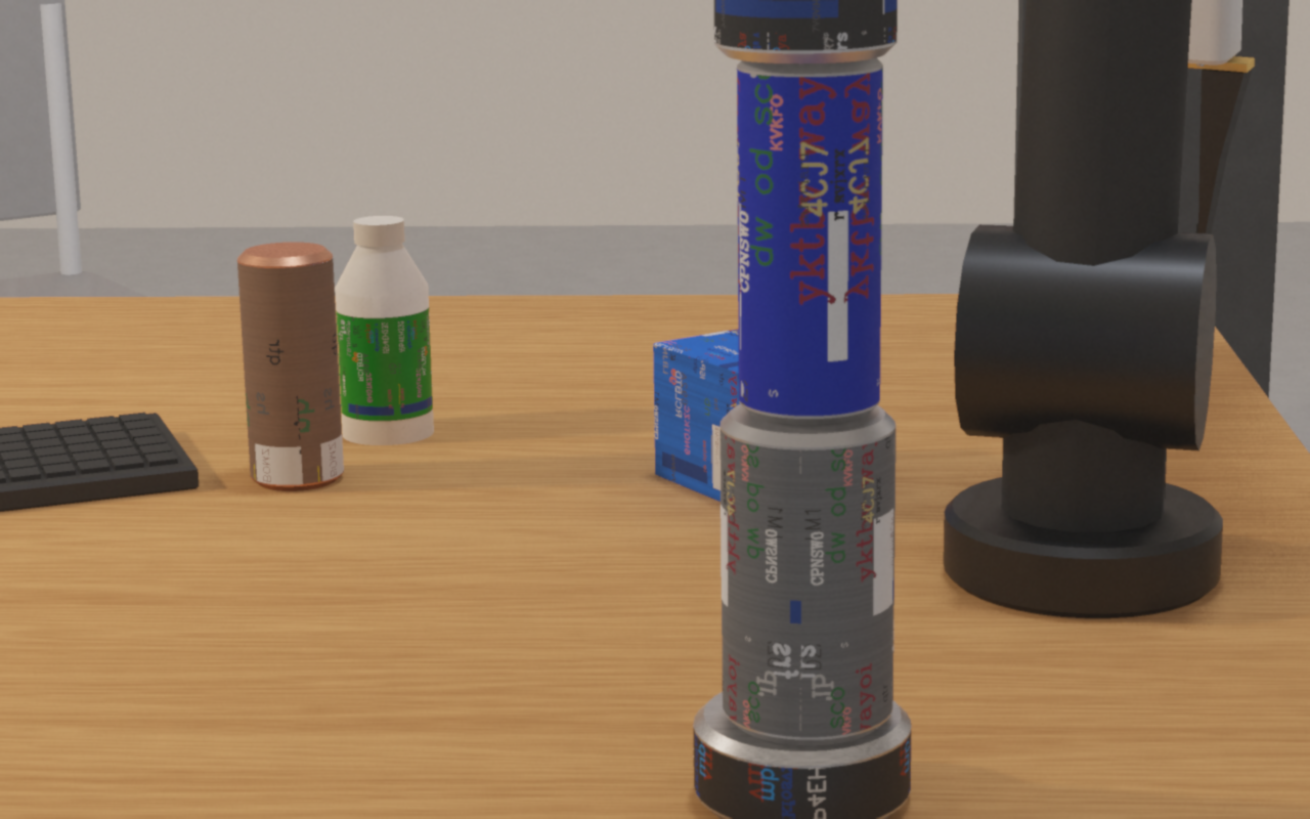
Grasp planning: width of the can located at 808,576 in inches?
~2.5 inches
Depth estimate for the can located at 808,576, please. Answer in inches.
~35.2 inches
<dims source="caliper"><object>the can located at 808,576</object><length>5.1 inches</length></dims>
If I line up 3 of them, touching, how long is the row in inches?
15.3 inches
